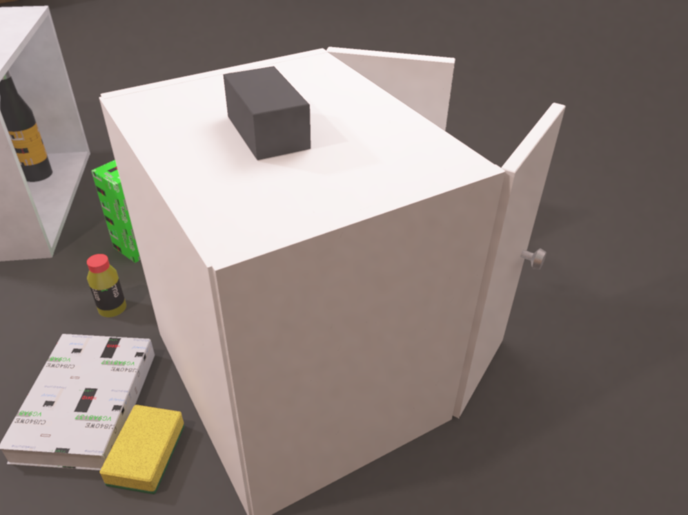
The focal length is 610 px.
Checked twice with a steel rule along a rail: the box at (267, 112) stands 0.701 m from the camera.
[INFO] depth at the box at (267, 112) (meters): 0.701
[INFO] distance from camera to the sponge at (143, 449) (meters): 0.936
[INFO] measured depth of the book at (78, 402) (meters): 0.997
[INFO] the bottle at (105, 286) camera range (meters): 1.161
